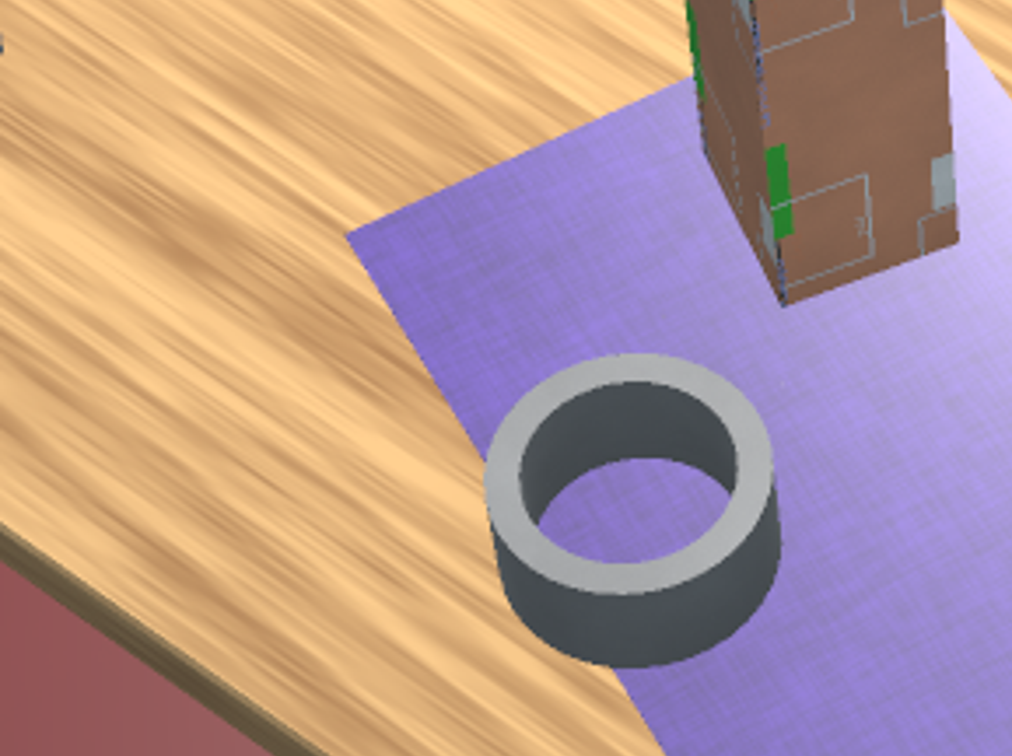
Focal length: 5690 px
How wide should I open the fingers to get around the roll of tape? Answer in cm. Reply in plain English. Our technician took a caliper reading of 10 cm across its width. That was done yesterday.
Width-wise, the roll of tape comes in at 10 cm.
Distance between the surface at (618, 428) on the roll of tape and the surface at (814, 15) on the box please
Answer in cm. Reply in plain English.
A straight line from the surface at (618, 428) on the roll of tape to the surface at (814, 15) on the box would be 18 cm long.
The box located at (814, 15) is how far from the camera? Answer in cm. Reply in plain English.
The box located at (814, 15) is at a depth of 198 cm.
